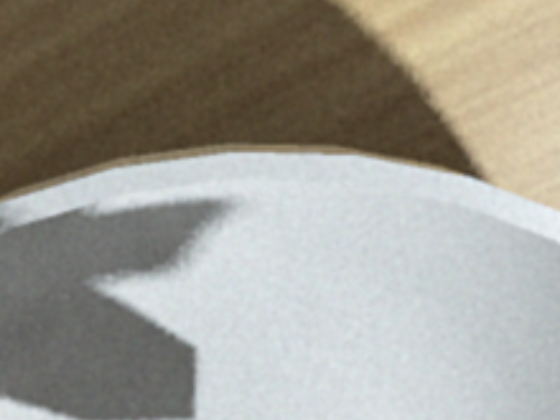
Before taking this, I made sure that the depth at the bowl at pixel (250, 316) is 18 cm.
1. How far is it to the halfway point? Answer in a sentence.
That would be 9 cm.
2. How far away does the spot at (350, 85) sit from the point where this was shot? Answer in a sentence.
It's 16.9 cm away.
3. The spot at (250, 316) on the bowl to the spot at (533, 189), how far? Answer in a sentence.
I get 5.4 cm.
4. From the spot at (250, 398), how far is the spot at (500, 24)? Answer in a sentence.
It comes to 7.9 cm.
